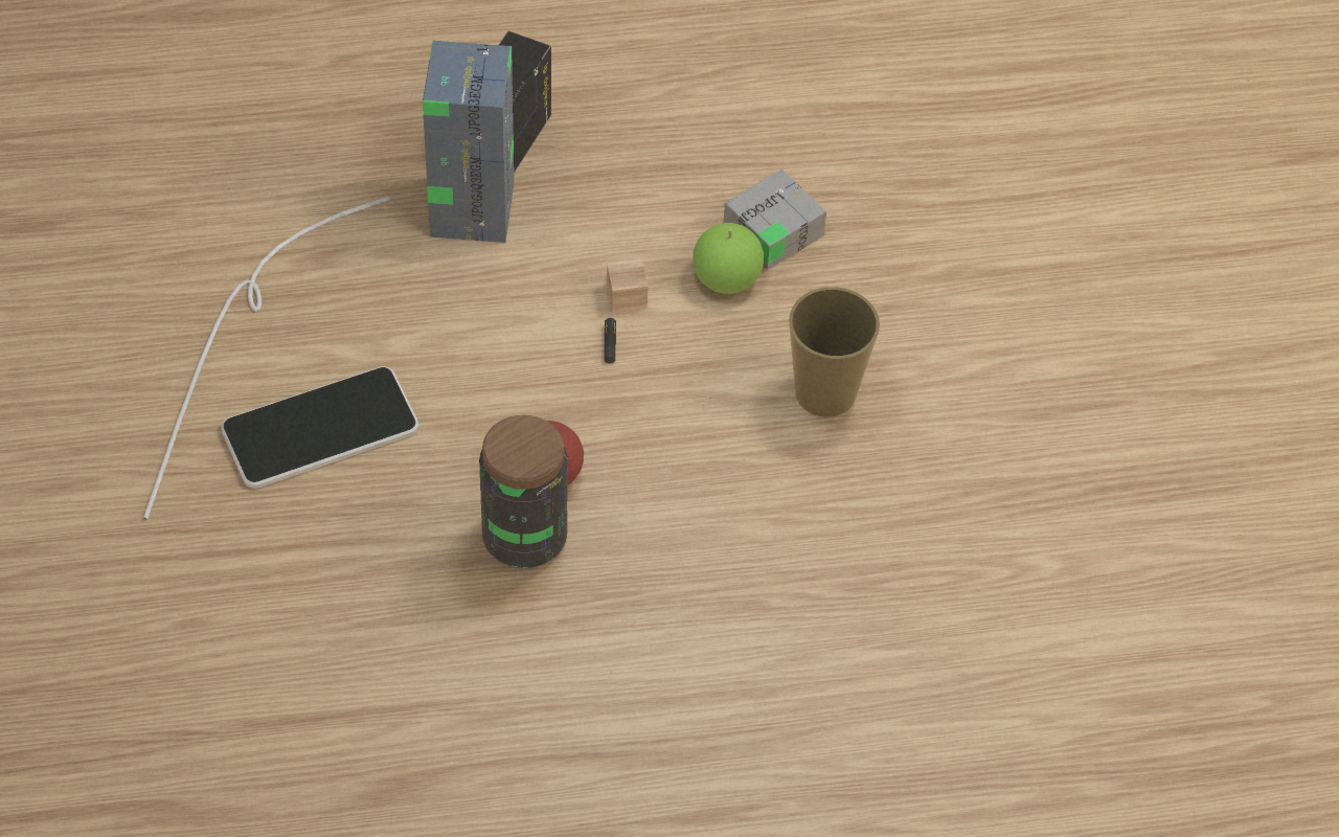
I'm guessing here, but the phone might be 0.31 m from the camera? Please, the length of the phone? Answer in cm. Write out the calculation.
Depth ≈ 256.0 cm
Edges: (232, 456), (406, 398)
Size in the image = √((406 - 232)² + (456 - 398)²) = 183 px
Focal length ≈ 2940 px
Real size = depth × size in the image / focal length = 256.0 × 183 / 2940 = 15.9 cm
